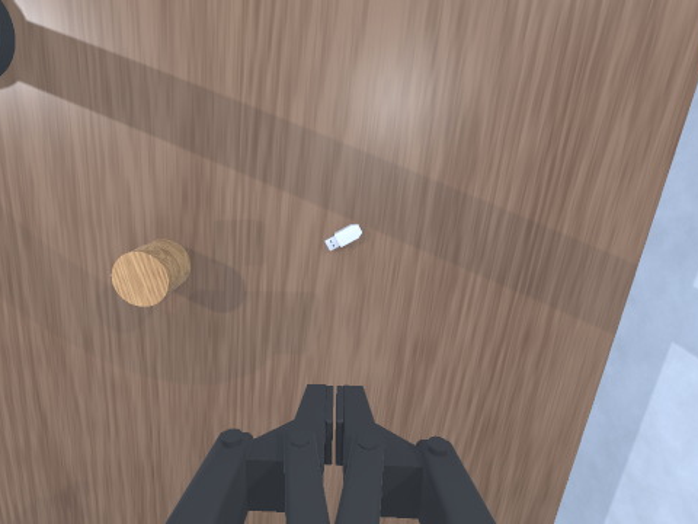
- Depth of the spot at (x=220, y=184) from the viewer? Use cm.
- 37.4 centimetres
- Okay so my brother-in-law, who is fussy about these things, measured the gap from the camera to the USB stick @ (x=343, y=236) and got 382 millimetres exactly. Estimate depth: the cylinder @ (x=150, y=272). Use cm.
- 33.8 centimetres
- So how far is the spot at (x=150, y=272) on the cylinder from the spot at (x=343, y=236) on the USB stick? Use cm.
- 18.7 centimetres
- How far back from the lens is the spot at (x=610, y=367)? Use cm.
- 71.9 centimetres
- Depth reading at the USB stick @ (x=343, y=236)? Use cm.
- 38.2 centimetres
